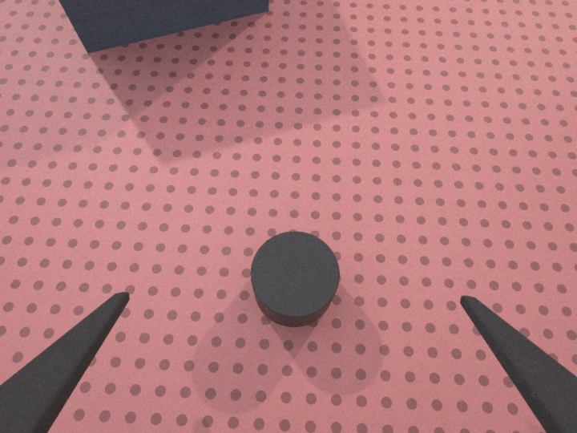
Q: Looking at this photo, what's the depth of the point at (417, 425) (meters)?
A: 0.152 meters
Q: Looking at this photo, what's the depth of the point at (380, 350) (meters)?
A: 0.163 meters
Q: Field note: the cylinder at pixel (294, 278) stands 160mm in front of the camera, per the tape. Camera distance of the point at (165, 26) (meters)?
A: 0.231 meters
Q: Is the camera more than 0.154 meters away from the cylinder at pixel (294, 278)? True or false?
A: true
